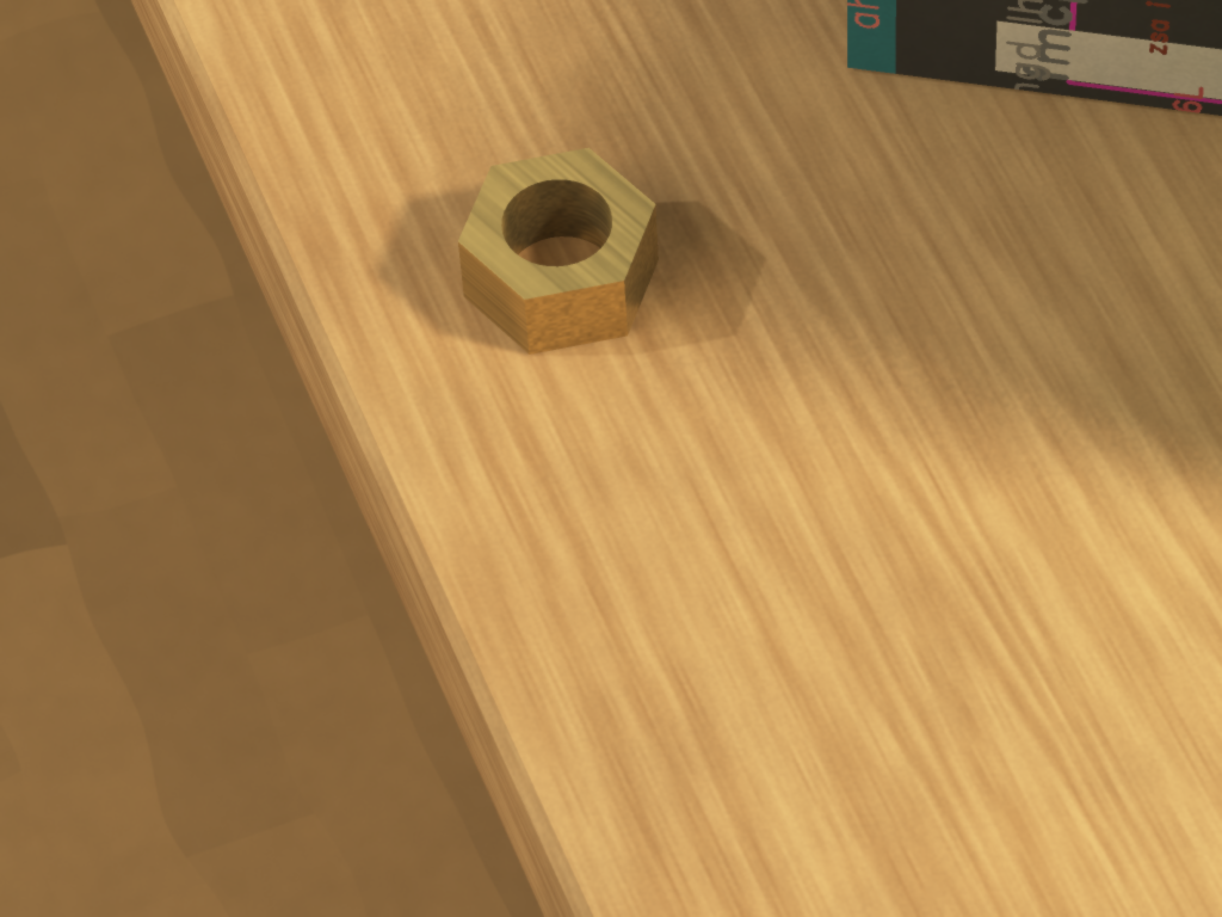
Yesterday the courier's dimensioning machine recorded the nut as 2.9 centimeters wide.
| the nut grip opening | 2.9 centimeters |
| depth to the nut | 72.3 centimeters |
